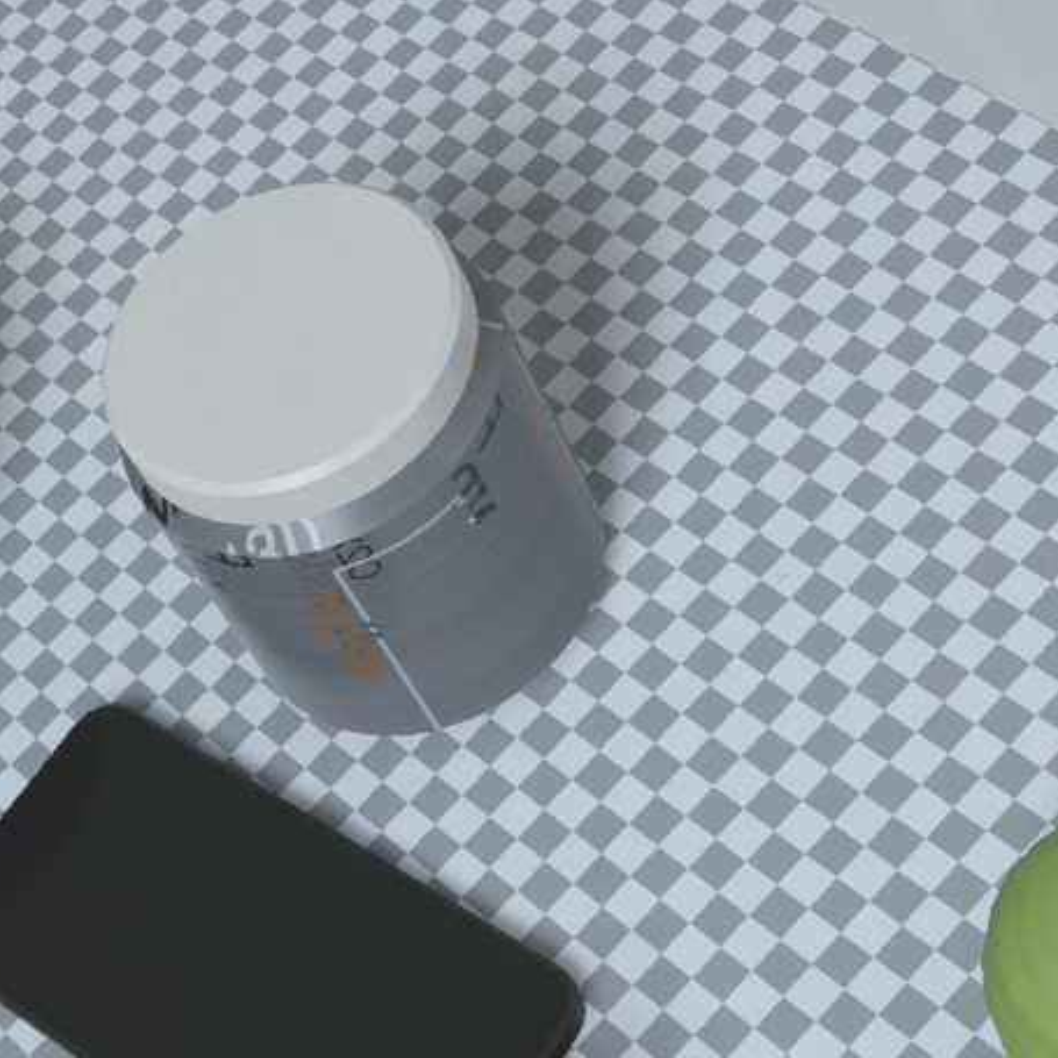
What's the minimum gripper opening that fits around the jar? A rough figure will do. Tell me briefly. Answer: About 9 cm.
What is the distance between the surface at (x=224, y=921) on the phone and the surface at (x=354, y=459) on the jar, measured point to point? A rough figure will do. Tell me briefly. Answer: The distance is about 12 cm.
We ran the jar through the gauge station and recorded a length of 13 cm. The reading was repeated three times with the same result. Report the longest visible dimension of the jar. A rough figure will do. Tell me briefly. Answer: Based on your figure, 13 cm.
